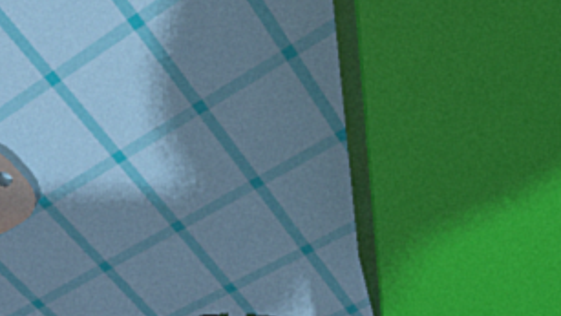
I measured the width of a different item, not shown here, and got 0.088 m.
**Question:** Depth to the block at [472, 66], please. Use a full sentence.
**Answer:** The distance between the lens and the block at [472, 66] is 0.09 m.

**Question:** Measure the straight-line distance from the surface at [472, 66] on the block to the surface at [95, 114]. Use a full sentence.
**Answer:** The vector from the surface at [472, 66] on the block to the surface at [95, 114] has a length of 0.079 m.

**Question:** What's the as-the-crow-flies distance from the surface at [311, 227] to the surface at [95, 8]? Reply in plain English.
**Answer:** Straight-line distance, the surface at [311, 227] to the surface at [95, 8]: 0.07 m.

